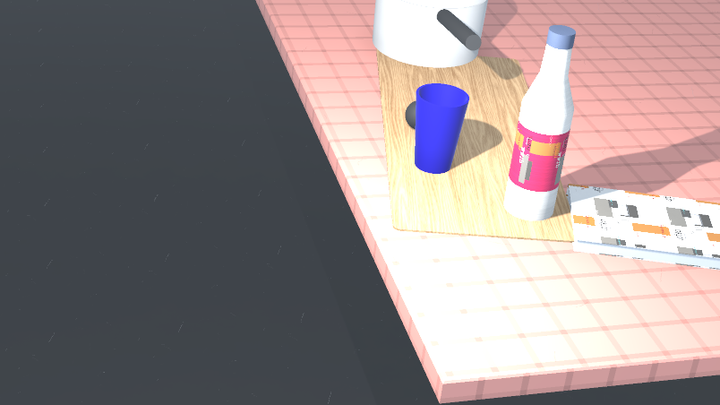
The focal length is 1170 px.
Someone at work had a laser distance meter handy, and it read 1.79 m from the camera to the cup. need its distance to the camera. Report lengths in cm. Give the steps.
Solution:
Distance ~ 179.0 cm (from the question)
Answer: 179.0 cm
